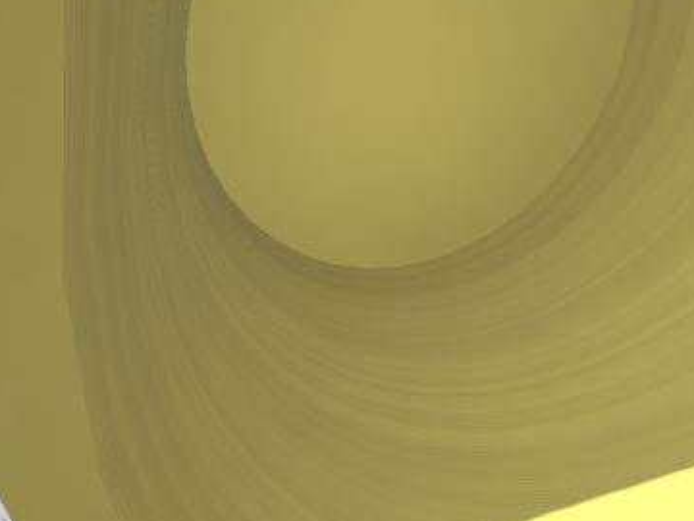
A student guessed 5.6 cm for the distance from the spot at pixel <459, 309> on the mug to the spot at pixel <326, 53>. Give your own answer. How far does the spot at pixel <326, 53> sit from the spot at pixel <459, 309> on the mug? ~4.4 cm
